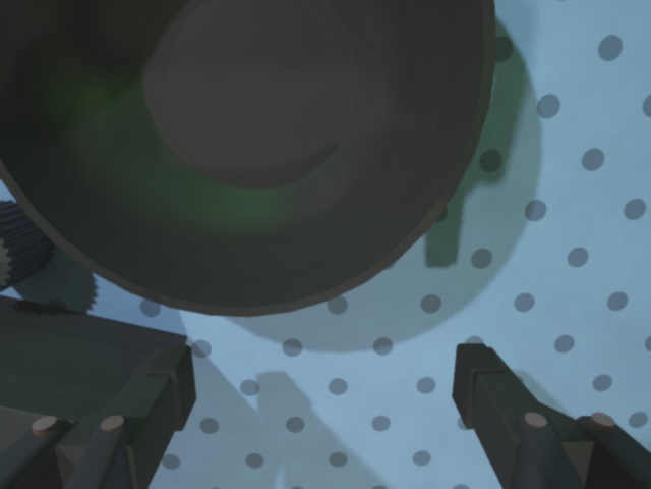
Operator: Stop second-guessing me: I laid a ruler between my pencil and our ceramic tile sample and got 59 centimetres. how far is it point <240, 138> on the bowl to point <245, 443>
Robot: Approx. 12.7 centimetres.
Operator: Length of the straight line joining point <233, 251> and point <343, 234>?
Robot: Approx. 3.6 centimetres.
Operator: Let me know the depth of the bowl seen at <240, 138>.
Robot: Approx. 14.6 centimetres.
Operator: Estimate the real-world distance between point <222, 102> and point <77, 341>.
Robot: Approx. 9.5 centimetres.
